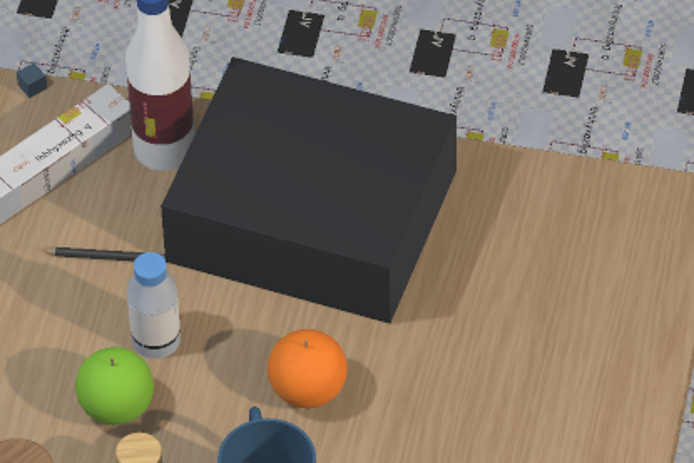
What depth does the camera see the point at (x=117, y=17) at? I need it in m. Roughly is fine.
5.6 m
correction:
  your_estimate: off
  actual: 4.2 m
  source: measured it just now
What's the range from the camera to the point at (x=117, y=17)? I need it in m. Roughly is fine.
4.2 m
